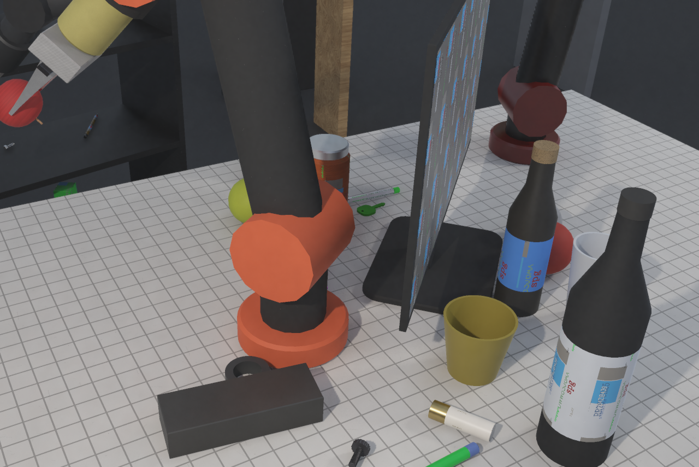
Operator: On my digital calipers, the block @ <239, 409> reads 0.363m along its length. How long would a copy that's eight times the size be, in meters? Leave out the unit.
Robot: 2.904
